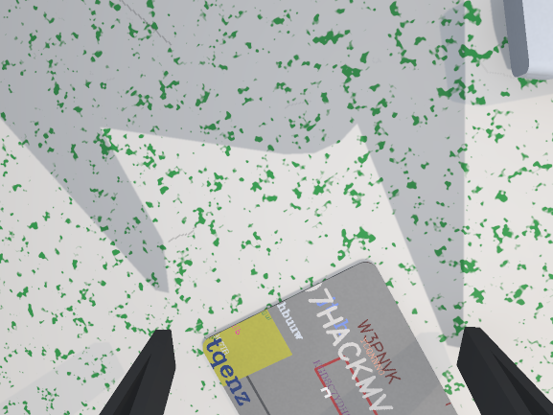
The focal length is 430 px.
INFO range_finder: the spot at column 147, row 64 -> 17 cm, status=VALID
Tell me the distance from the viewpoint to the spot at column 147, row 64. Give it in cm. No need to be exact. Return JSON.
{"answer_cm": 17}
